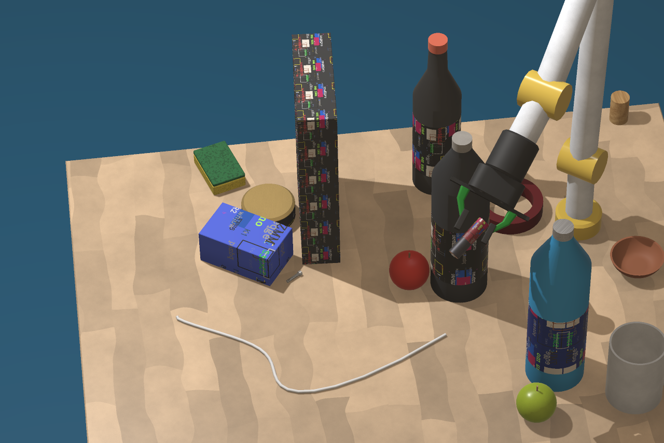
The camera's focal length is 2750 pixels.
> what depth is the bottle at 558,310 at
Approximately 13 feet
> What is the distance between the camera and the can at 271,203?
Approximately 14.2 feet
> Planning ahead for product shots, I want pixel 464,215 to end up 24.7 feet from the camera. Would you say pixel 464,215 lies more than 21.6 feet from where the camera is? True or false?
False
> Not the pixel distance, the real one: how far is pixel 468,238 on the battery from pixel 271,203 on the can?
Approximately 1.7 feet
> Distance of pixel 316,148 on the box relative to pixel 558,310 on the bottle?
Approximately 1.5 feet
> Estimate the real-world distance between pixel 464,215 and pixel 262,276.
Approximately 1.5 feet
